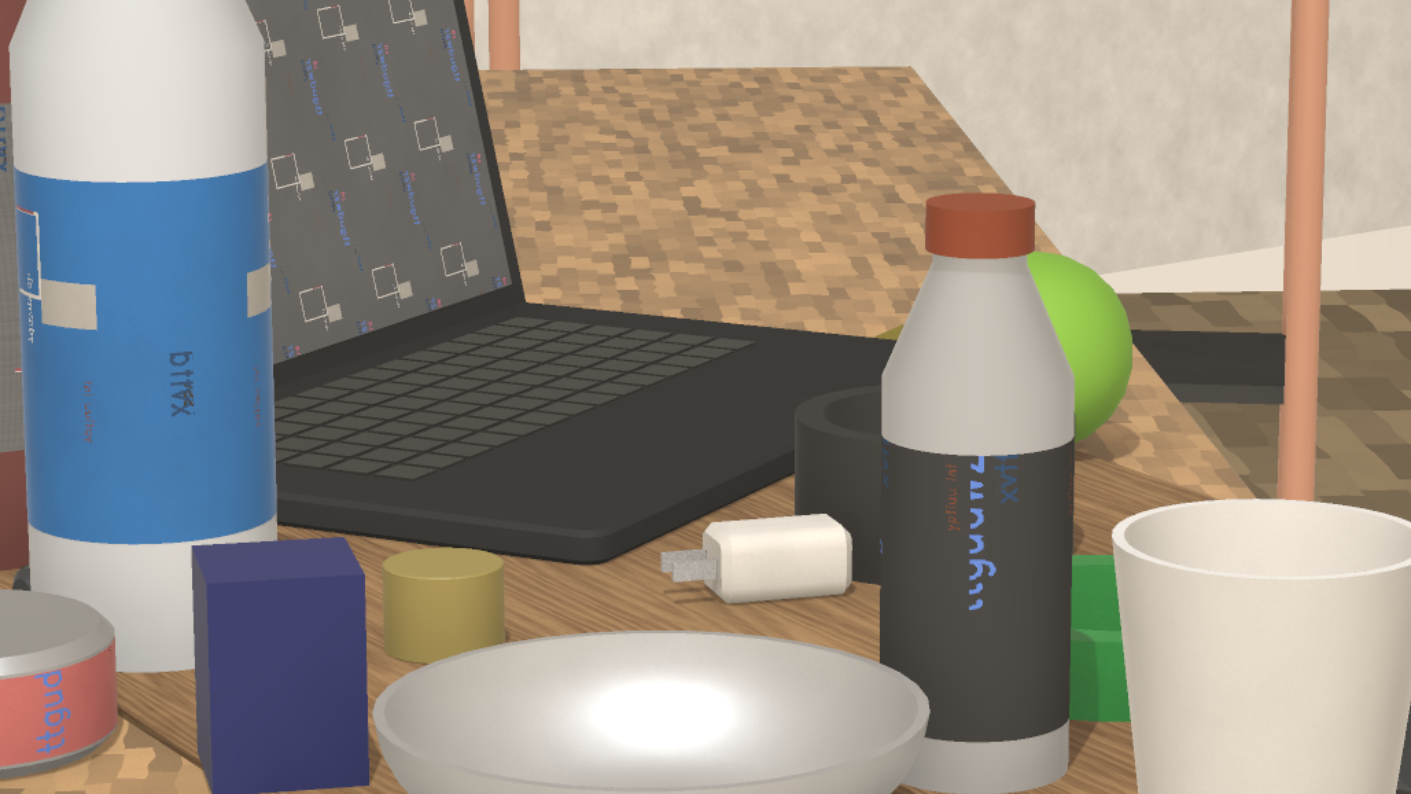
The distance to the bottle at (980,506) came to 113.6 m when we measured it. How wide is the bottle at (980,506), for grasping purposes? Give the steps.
113.6 m can't be right, so I'll go by the picture.
Depth ≈ 113.6 cm
Edges: (882, 492), (1073, 494)
Apparent span = √((1073 - 882)² + (494 - 492)²) = 191 px
Focal length ≈ 4140 px
Real span = depth × apparent span / focal length = 113.6 × 191 / 4140 = 5.2 cm
